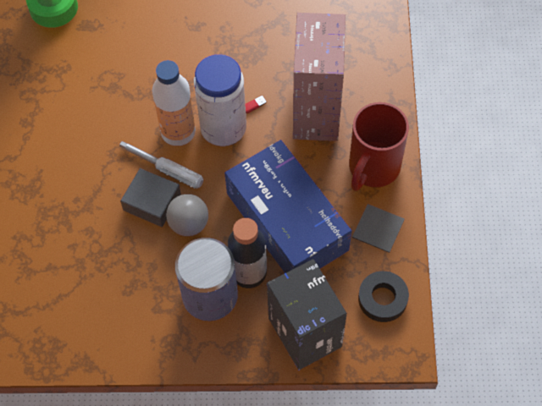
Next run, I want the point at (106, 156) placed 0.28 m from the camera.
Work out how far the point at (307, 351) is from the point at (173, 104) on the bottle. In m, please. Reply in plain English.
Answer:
Straight line: 0.38 m.
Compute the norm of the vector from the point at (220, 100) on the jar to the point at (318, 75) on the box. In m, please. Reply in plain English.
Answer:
I'd say 0.14 m.
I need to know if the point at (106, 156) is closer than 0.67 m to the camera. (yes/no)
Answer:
No.
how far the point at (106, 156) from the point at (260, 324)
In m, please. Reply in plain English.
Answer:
Close to 0.34 m.
